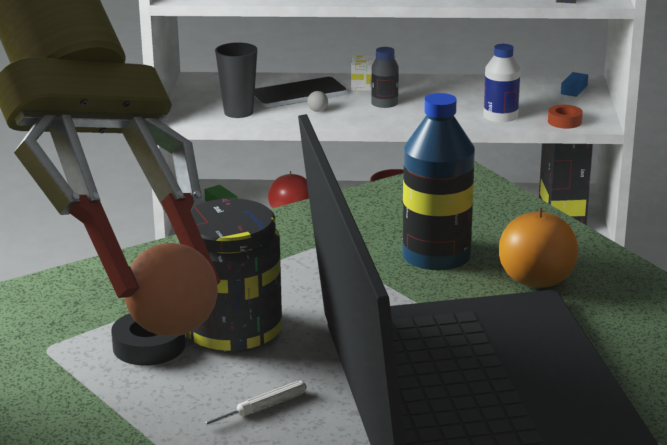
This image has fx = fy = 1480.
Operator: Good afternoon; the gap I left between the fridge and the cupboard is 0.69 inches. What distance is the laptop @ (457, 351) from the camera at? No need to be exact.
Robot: 50 inches.
